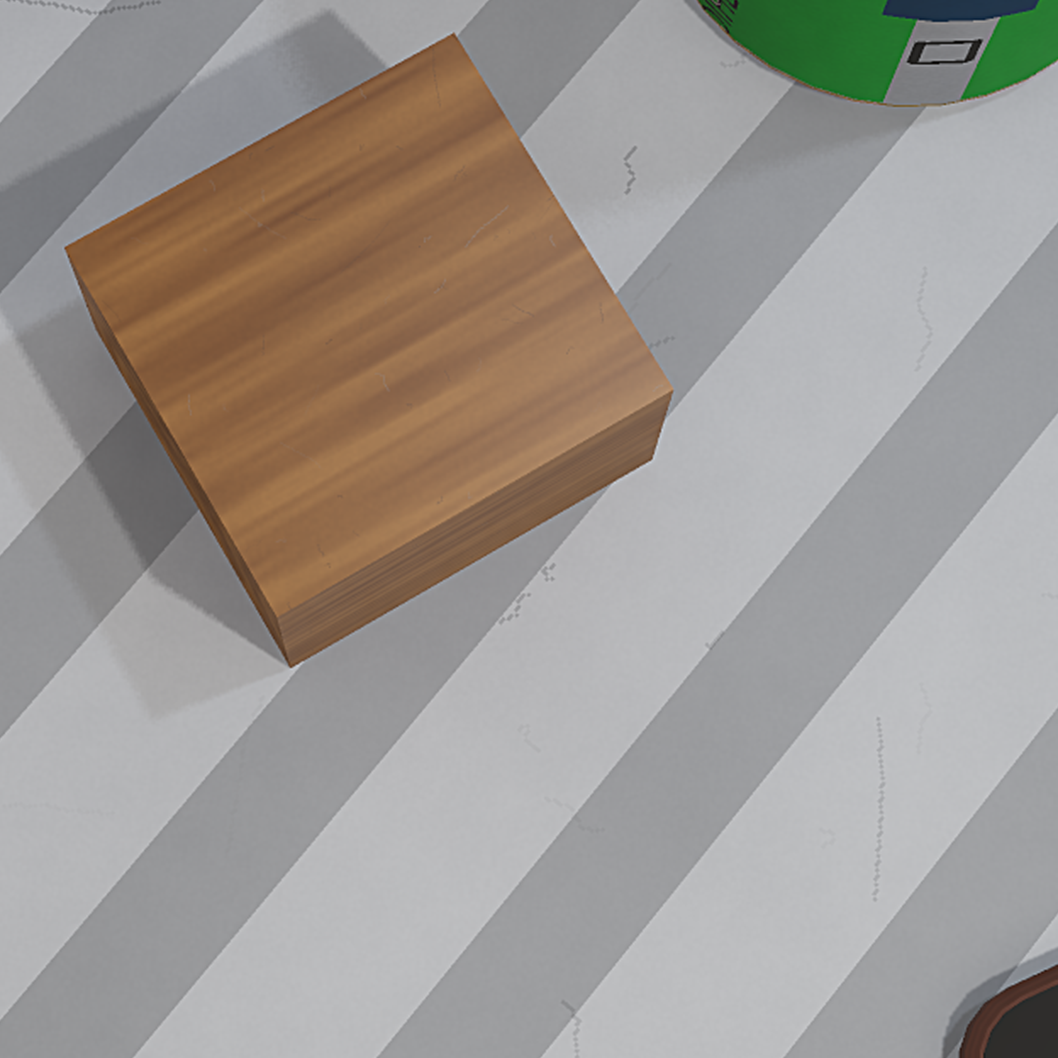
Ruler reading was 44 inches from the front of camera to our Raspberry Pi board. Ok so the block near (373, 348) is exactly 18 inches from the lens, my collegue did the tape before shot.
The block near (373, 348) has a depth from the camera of 18 inches.
